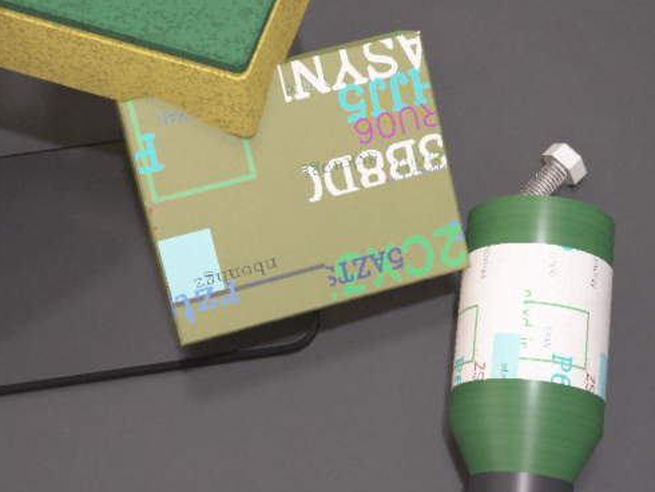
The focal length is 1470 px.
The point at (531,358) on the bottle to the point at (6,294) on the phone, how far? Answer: 16.6cm
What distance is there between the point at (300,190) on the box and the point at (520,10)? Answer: 12.4cm
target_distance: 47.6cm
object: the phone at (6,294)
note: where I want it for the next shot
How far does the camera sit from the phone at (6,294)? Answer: 46.1cm
